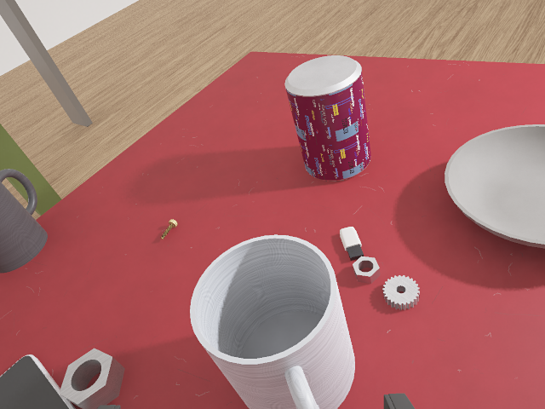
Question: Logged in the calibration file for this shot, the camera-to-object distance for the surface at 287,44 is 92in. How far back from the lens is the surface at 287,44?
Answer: 92in

